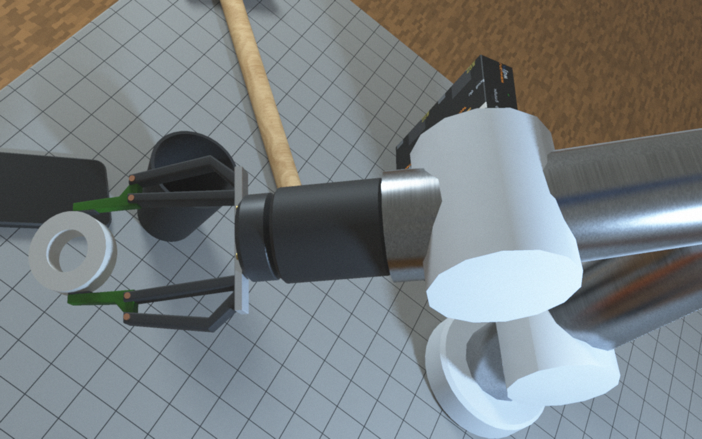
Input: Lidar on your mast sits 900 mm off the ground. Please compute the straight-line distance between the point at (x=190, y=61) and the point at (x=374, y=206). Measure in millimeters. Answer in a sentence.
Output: I'd say 427 mm.
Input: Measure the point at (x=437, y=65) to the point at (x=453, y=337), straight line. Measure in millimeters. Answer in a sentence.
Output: It's about 1616 mm.
